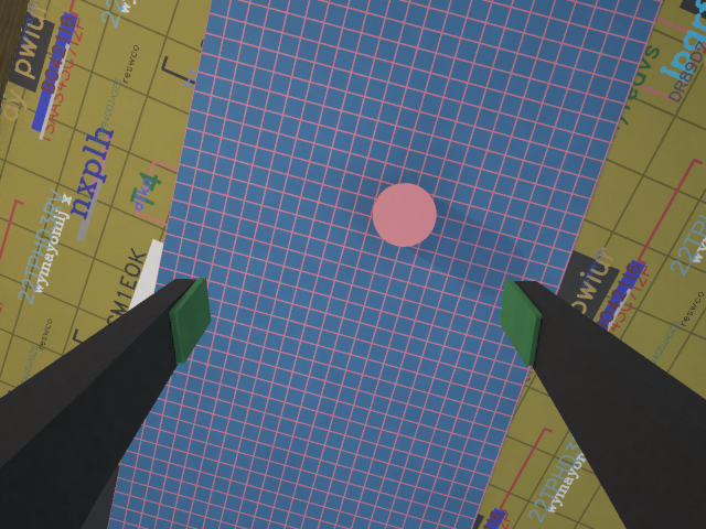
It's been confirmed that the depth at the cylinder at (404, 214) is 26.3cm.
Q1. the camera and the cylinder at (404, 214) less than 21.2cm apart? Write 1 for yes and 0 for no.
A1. 0

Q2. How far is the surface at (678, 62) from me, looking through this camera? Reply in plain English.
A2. 27.2cm.

